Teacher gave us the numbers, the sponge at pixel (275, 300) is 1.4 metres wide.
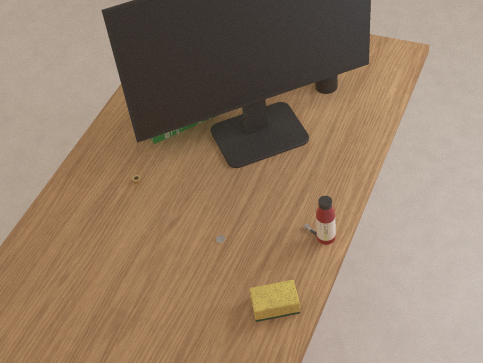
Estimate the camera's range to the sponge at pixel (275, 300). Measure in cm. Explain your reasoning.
1.4 metres can't be right, so I'll go by the picture.
Real size ≈ 9.7 cm
Edge pixels: (252, 305), (298, 296)
Apparent size = √((298 - 252)² + (305 - 296)²) = 47 px
Focal length ≈ 820 px
Depth = focal length · real size / apparent size = 820 · 9.7 / 47 = 169.2 cm
